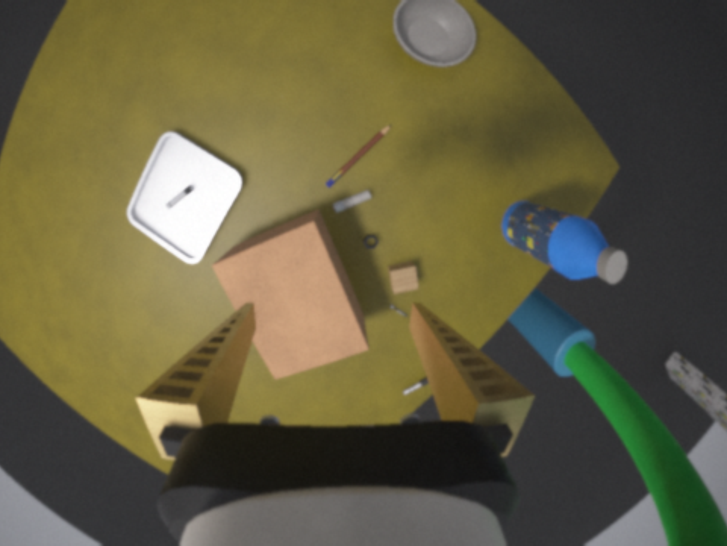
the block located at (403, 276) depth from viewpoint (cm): 40
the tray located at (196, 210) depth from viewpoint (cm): 37
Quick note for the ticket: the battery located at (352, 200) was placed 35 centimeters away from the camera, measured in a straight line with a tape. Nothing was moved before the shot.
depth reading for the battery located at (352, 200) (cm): 35
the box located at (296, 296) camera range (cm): 31
